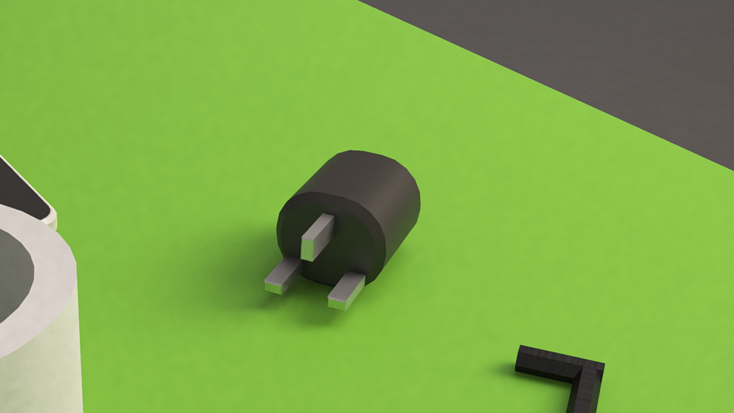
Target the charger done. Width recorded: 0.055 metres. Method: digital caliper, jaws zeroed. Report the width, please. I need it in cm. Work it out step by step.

Actual size = 5.5 cm (from the question)
So the width is 5.5 cm.
